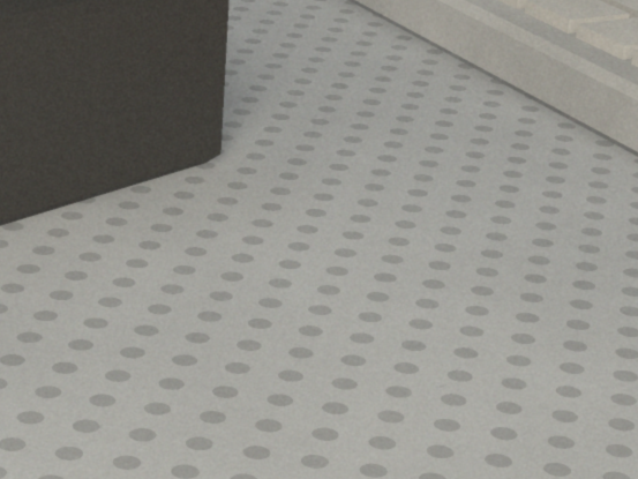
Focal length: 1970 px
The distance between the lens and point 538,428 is 28 centimeters.
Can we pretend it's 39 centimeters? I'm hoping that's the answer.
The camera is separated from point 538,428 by 28 centimeters.
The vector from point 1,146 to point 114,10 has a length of 3 centimeters.
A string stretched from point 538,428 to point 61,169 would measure 10 centimeters.
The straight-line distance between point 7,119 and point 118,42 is 3 centimeters.
